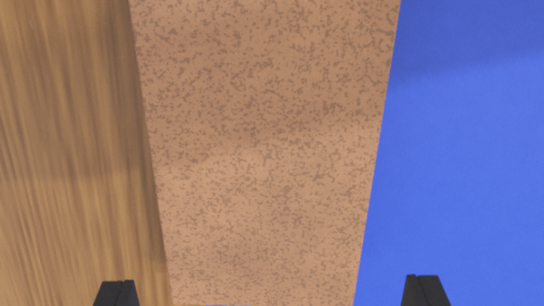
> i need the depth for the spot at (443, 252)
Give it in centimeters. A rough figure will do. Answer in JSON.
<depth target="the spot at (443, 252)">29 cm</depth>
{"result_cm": 29}
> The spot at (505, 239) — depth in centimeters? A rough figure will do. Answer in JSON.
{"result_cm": 28}
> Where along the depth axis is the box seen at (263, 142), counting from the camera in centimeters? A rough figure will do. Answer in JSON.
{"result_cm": 21}
